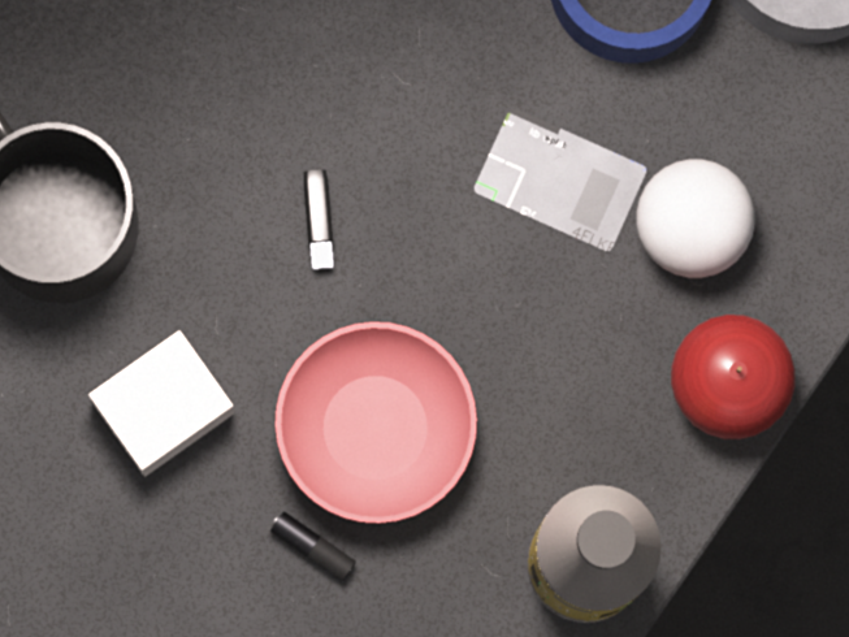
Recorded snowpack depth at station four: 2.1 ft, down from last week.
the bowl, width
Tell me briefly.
Probably around 0.4 ft.

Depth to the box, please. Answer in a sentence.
The box sits about 8.6 ft away.

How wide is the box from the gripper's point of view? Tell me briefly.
0.2 ft or so.

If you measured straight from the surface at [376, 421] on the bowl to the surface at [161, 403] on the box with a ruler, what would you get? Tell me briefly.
Around 0.4 ft.

